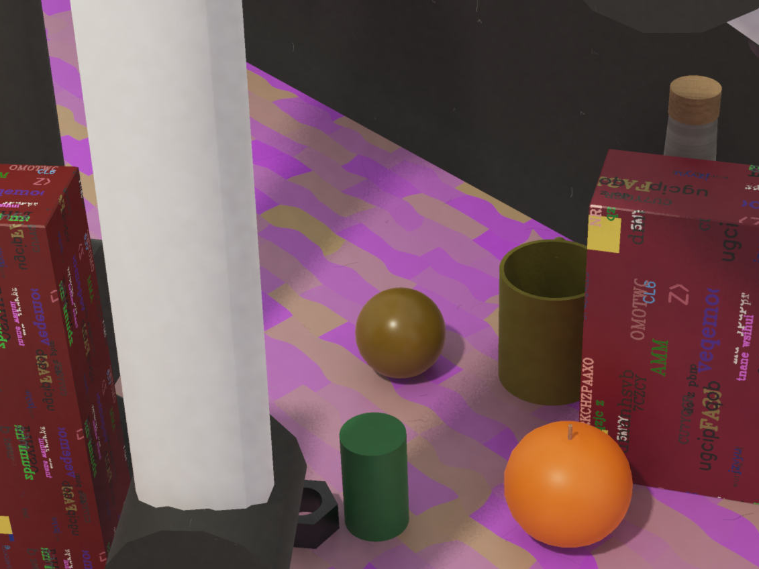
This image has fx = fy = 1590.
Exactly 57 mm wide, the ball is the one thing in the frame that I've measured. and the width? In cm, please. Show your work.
True size = 5.7 cm, as given
Answer: 5.7 cm
